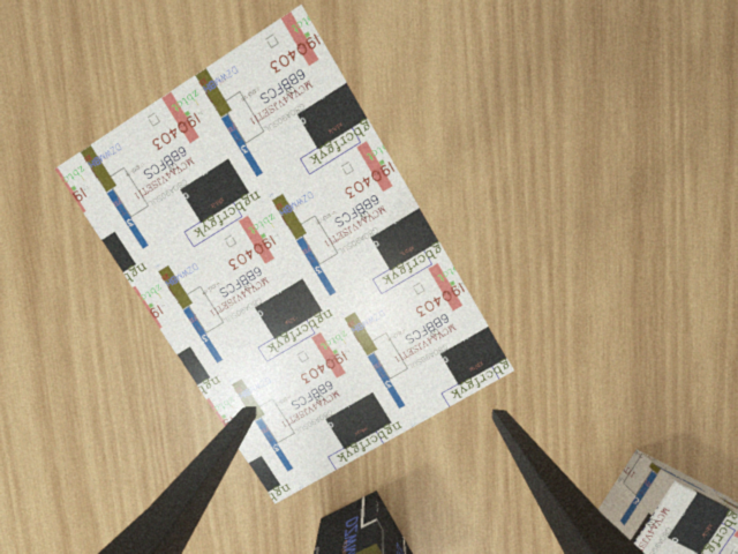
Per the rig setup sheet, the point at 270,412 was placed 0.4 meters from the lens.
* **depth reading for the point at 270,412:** 0.4 meters
